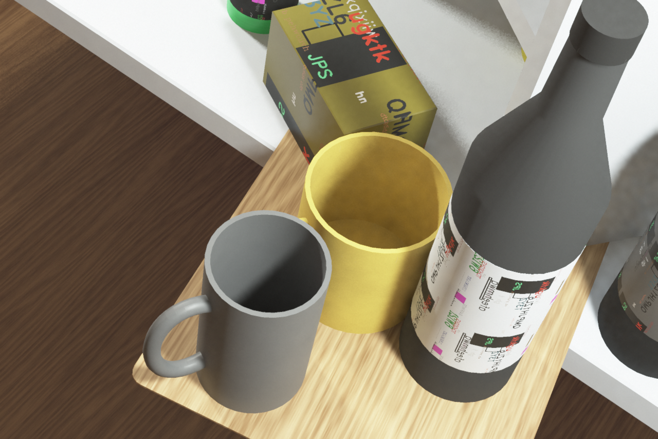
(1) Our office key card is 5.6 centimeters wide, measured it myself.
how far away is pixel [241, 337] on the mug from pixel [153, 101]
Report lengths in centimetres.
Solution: ~122.4 centimeters
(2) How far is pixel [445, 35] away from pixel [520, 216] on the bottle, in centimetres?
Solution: ~34.3 centimeters
